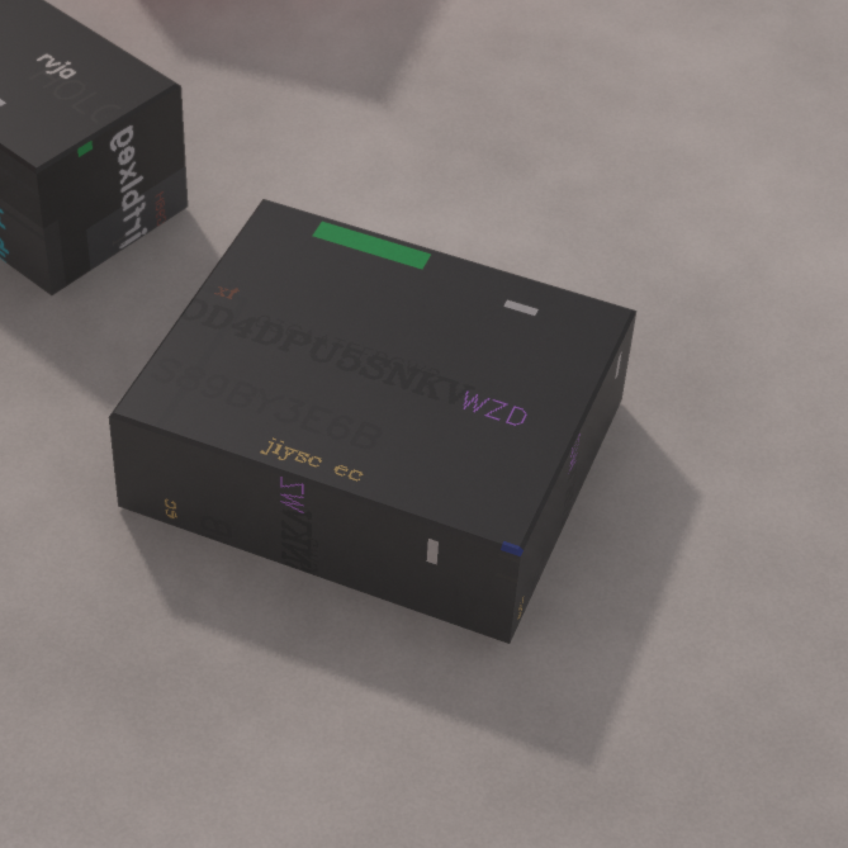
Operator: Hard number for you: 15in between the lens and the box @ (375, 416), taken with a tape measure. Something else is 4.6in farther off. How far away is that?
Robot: 19.6in
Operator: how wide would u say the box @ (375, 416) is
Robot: 3.5in
